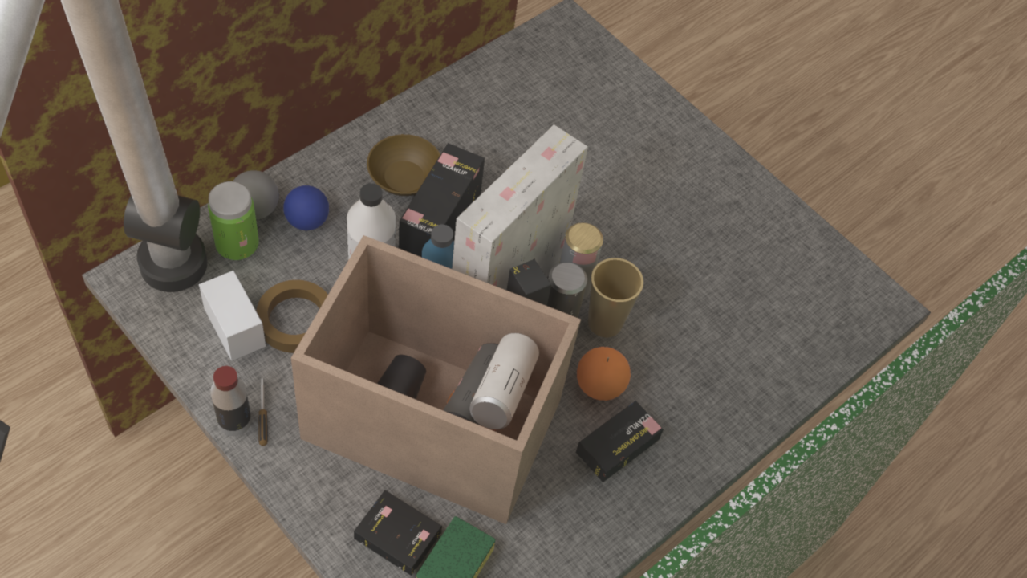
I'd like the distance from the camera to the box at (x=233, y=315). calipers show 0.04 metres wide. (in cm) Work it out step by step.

Actual span = 4.0 cm (from the question)
Opposite edges: (213, 324), (252, 305)
Span in pixels = sqrt((252 - 213)^2 + (324 - 305)^2) = 43 px
Focal length ≈ 1260 px
Distance from the camera = focal length * actual span / span in pixels = 1260 * 4.0 / 43 = 117.2 cm
